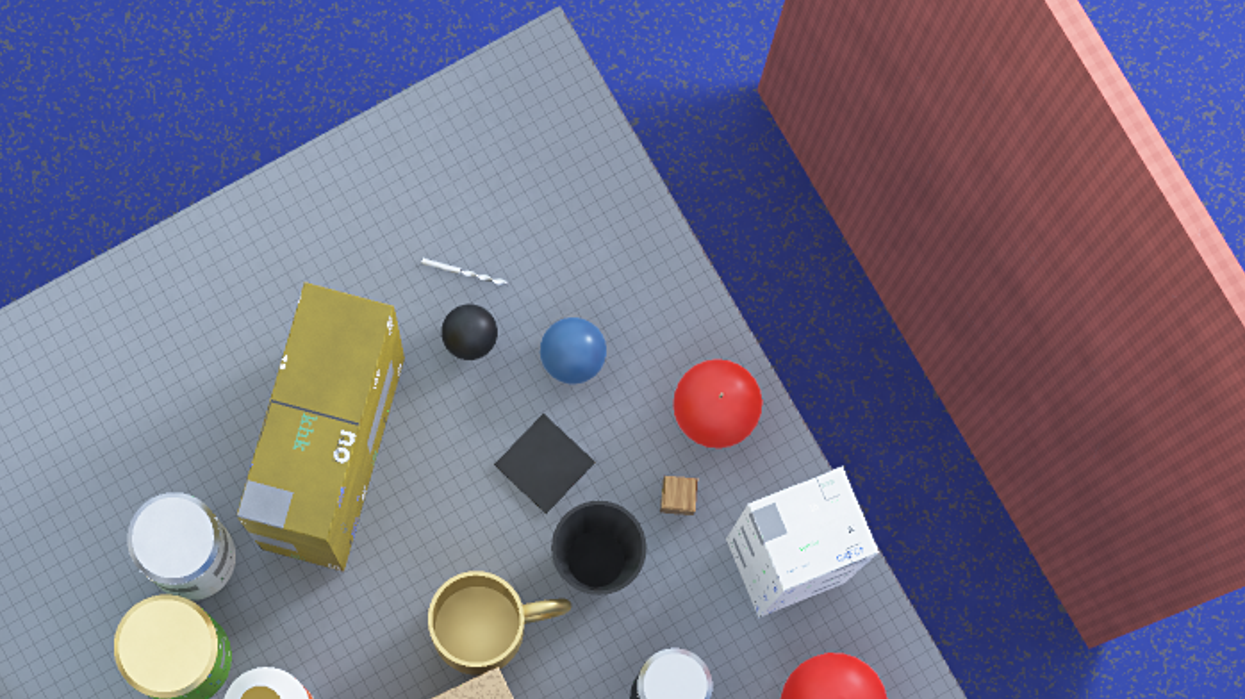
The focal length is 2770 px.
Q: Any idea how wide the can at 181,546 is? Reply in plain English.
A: It's about 0.06 m across.
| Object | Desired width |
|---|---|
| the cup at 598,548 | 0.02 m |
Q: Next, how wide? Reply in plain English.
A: Something like 0.07 m.
